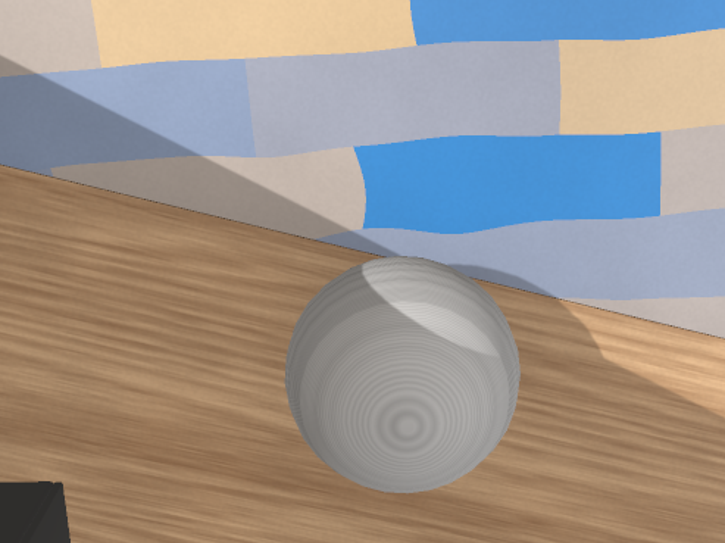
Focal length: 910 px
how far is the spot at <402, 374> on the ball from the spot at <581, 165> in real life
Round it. About 6cm.
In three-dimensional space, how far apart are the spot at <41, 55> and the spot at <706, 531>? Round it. The distance is about 16cm.
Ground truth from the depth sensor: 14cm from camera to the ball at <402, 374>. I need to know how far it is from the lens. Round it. 14cm.
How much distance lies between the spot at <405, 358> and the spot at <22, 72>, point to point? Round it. I get 9cm.
